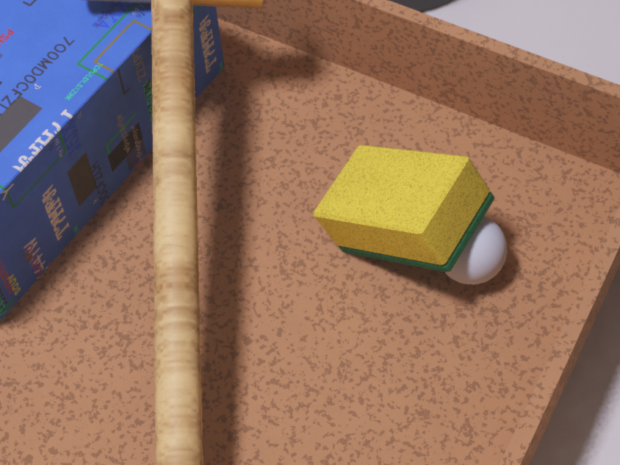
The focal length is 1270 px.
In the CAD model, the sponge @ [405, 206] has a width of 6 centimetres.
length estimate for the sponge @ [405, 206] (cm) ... 9
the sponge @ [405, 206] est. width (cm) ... 6
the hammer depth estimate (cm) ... 64
